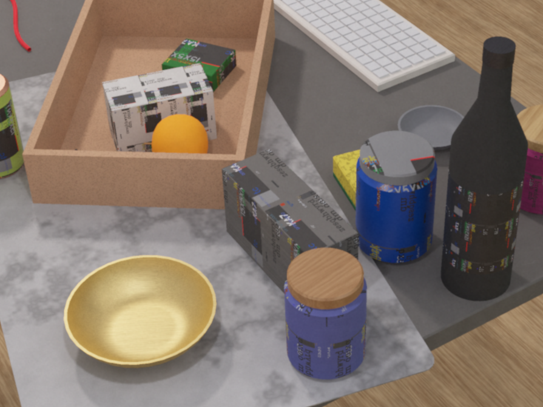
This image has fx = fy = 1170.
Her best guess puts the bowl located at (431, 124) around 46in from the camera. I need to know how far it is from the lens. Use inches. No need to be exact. 59
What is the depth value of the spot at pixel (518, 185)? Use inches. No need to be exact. 46
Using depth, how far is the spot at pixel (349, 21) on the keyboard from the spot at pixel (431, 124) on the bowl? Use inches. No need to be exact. 10
